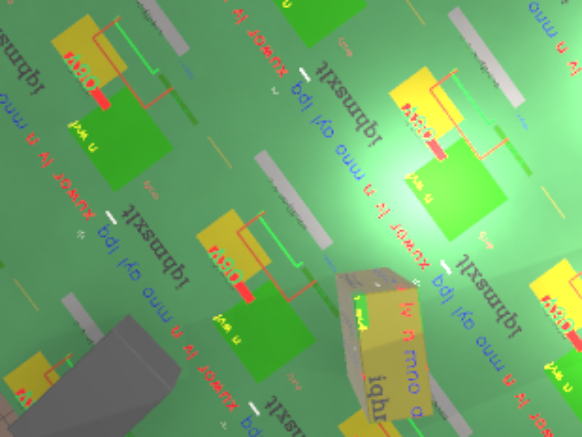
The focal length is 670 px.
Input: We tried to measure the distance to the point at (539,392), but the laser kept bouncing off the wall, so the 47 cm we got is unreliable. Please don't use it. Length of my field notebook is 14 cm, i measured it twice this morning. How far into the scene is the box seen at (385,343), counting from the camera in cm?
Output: 35.9 cm
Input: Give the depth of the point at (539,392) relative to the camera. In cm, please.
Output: 45.6 cm
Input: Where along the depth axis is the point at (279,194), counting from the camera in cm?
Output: 44.2 cm
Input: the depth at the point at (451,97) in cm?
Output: 44.4 cm
